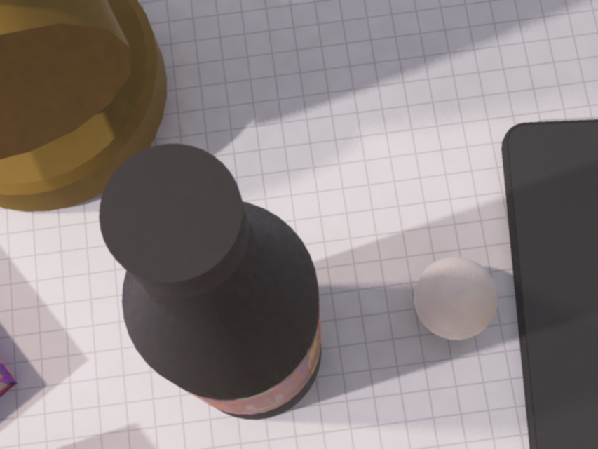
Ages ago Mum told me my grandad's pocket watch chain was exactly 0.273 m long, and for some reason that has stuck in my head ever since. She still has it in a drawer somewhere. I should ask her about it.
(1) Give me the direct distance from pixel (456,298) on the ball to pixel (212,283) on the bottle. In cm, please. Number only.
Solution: 20.2
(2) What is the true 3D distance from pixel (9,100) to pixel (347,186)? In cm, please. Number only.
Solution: 16.2
